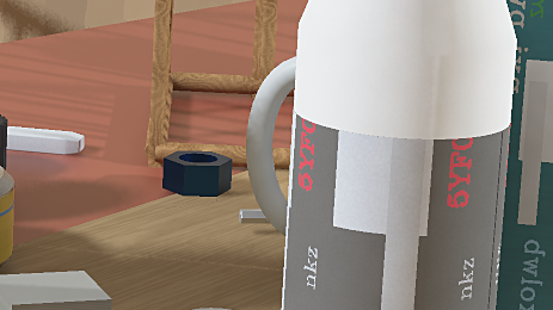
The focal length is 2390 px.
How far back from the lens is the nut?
Around 1009 millimetres.
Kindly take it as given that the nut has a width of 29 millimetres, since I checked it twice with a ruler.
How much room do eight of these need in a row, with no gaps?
That would be 232 millimetres.
